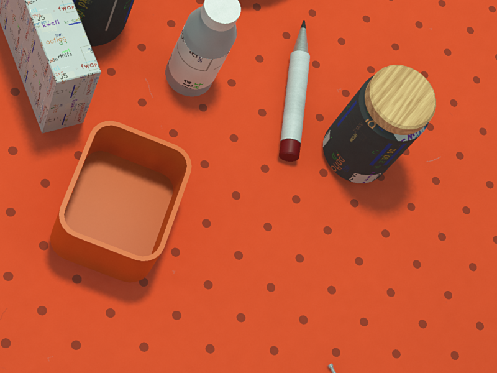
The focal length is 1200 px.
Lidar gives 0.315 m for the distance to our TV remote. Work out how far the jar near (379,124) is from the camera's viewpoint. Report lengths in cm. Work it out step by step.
Actual span ≈ 6.1 cm
Edges: (352, 98), (405, 149)
Apparent span = √((405 - 352)² + (149 - 98)²) = 74 px
Distance from the camera = focal length × actual span / apparent span = 1200 × 6.1 / 74 = 98.9 cm
